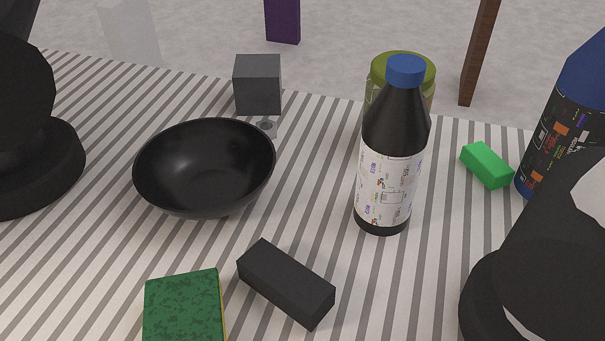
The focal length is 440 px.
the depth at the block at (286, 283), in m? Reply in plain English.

The camera sees the block at (286, 283) at a depth of 0.364 m.

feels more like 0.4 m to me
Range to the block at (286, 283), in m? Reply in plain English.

The distance from the camera to the block at (286, 283) is 0.364 m.

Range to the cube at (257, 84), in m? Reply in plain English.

The cube at (257, 84) sits 0.544 m from the camera.

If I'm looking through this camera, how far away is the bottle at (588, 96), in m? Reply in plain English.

The camera sees the bottle at (588, 96) at a depth of 0.367 m.

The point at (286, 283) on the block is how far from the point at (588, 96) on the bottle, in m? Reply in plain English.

Measured in 3D, the distance from the point at (588, 96) on the bottle to the point at (286, 283) on the block is 0.298 m.

